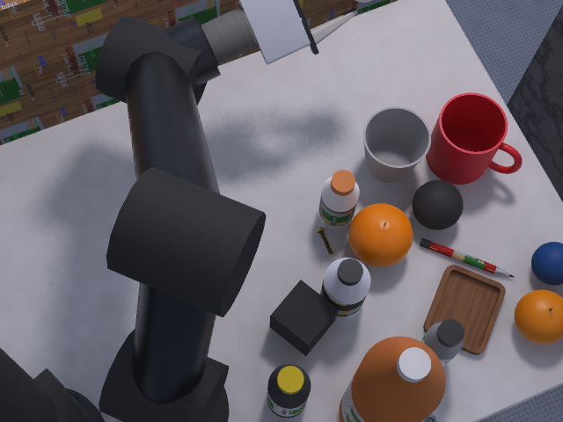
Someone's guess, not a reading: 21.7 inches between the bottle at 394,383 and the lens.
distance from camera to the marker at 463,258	47.4 inches
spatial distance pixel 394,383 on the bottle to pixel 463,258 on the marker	14.6 inches
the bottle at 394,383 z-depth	34.4 inches
